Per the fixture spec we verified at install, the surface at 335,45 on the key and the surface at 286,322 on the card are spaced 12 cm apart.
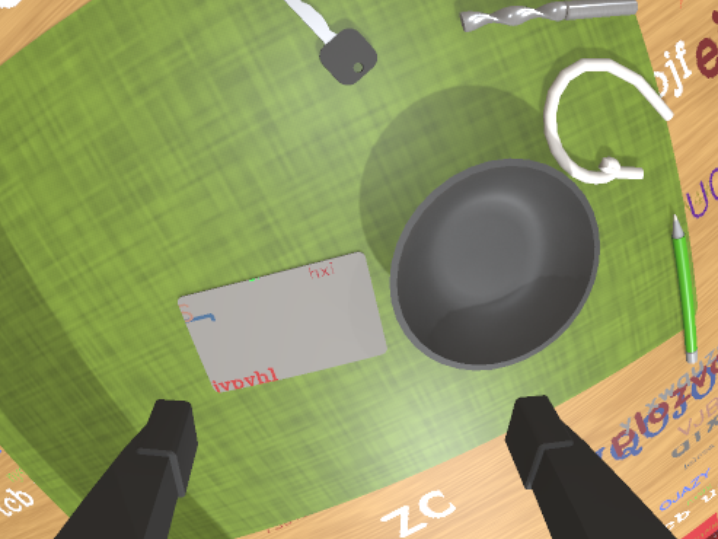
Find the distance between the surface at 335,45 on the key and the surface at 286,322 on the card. 12 cm
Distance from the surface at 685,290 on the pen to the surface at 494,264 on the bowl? 12.1 cm
